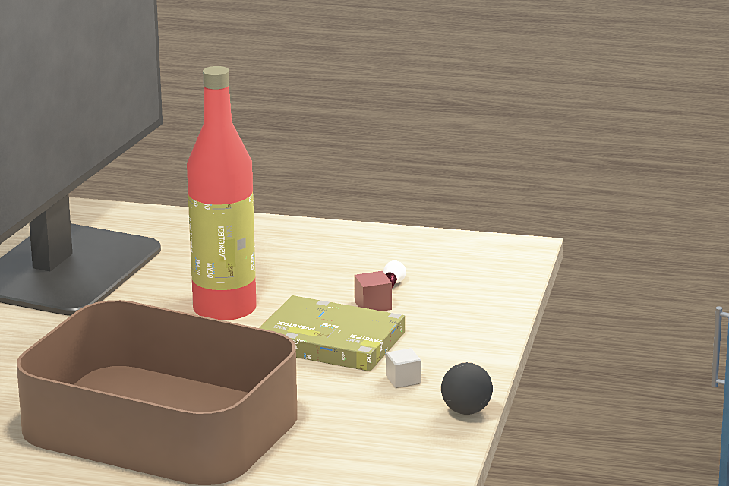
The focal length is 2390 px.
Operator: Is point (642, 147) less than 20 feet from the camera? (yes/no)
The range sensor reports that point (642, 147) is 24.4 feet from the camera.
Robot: no
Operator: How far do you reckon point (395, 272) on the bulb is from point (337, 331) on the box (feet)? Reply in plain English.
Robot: It comes to 0.7 feet.
